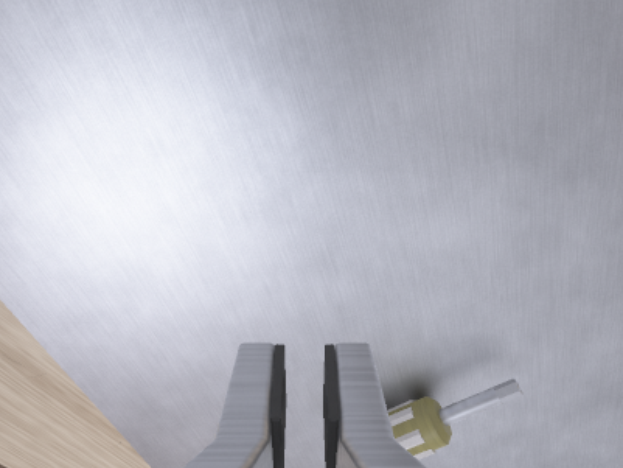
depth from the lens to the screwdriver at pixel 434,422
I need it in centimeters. Around 22.3 centimeters.
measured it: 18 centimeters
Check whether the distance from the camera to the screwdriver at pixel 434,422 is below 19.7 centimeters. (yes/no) yes
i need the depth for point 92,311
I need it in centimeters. 16 centimeters from the camera.
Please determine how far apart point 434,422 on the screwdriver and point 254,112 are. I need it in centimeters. It comes to 12.8 centimeters.
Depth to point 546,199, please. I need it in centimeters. 14.5 centimeters from the camera.
